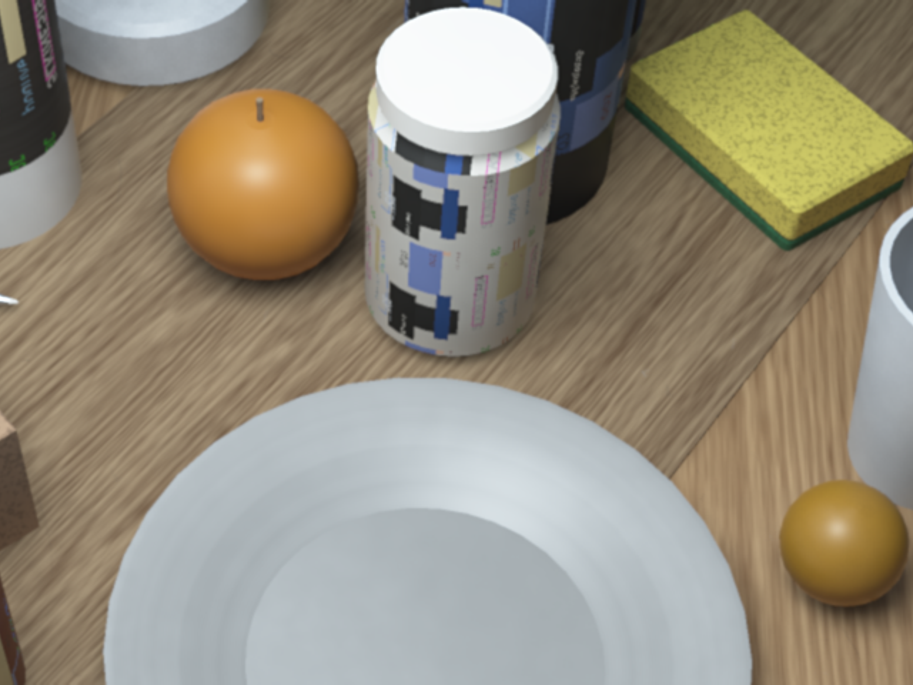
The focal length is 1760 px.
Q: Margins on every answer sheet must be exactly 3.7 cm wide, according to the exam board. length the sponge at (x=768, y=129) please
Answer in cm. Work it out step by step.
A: Distance: about 73.4 cm
Edges: (676, 43), (862, 209)
Size in pixels = sqrt((862 - 676)^2 + (209 - 43)^2) = 249 px
True size = distance * size in pixels / focal length = 73.4 * 249 / 1760 = 10.4 cm
